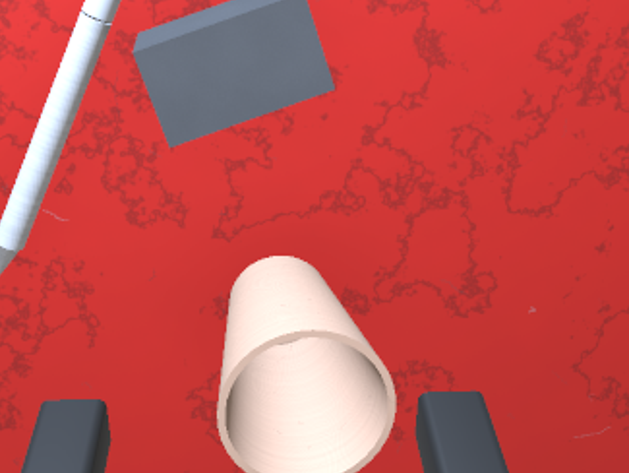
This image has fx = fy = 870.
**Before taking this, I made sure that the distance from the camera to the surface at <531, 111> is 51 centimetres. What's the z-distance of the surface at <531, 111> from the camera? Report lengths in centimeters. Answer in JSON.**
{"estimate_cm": 51}

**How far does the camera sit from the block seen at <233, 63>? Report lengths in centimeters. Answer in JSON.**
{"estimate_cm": 40.9}

